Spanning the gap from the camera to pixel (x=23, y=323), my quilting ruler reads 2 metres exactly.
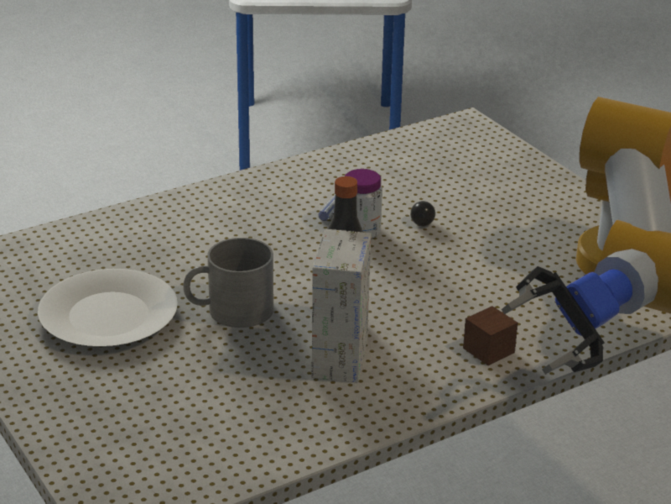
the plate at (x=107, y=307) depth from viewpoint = 2.03 metres
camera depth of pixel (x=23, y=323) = 2 metres
